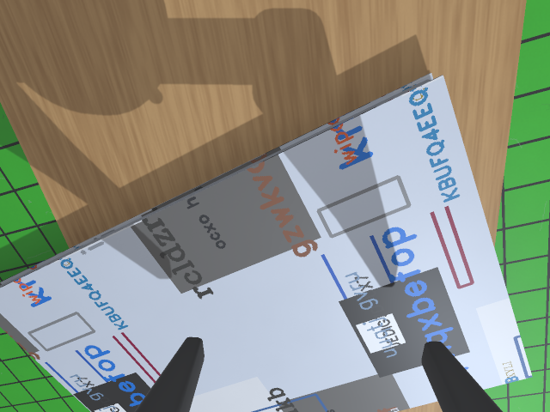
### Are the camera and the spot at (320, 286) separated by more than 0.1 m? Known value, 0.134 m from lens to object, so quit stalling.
yes

